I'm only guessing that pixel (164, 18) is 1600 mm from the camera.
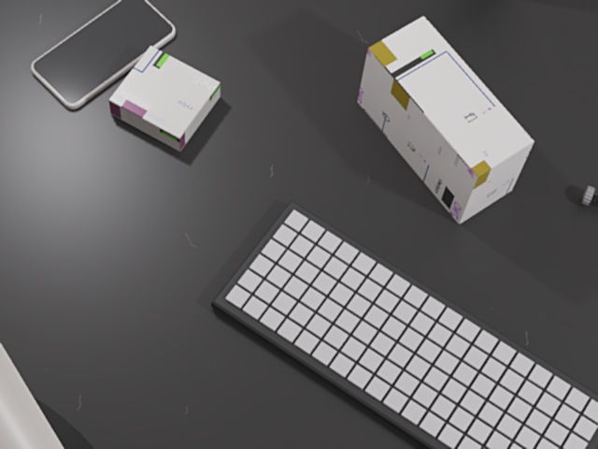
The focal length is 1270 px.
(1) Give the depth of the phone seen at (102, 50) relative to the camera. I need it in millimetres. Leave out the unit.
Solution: 1278
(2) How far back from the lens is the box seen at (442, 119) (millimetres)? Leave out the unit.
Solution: 1163
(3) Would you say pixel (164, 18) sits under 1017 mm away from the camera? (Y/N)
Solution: N
